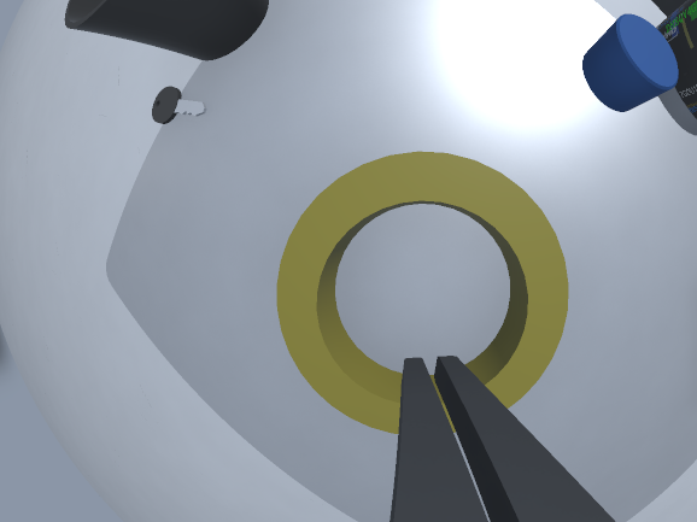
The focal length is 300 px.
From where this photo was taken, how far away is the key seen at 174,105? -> 13.7 cm
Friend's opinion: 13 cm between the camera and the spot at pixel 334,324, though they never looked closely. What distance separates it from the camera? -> 12.6 cm
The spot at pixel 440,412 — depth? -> 6.2 cm
